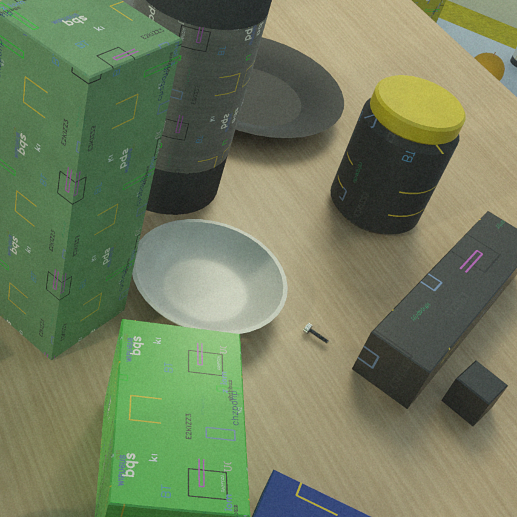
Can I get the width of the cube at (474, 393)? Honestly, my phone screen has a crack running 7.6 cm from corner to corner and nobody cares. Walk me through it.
Distance ~ 53.6 cm
Edges: (456, 378), (491, 407)
Size in pixels = sqrt((491 - 456)**2 + (407 - 378)**2) = 45 px
Focal length ~ 850 px
Actual size = distance * size in pixels / focal length = 53.6 * 45 / 850 = 2.8 cm
